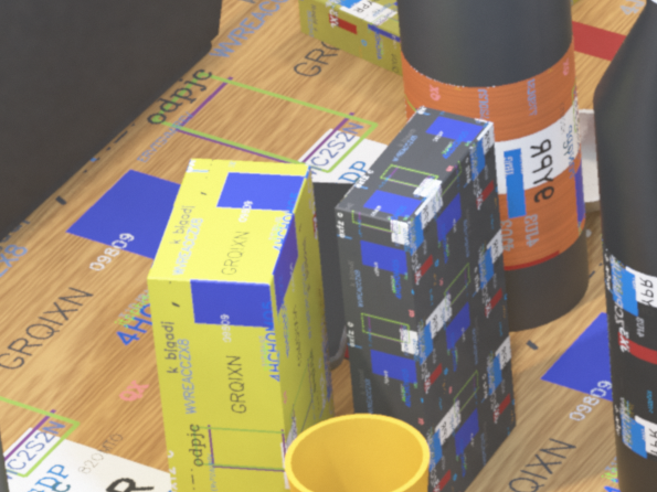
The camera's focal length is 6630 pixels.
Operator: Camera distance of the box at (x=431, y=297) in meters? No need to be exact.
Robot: 3.2 metres
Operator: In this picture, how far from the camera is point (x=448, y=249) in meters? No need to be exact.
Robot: 3.2 metres
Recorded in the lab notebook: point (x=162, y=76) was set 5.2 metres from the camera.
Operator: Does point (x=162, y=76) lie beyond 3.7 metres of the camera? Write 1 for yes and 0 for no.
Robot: 1
